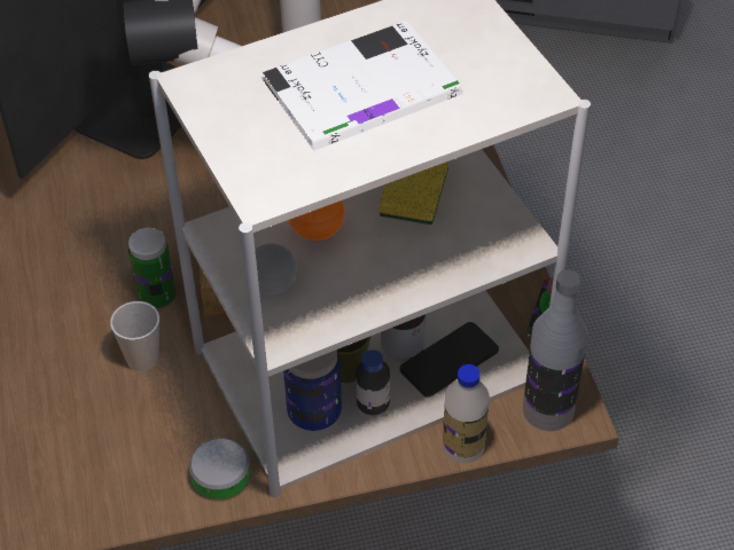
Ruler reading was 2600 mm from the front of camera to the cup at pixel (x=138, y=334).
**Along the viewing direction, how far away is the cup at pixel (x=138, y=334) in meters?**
2.6 metres

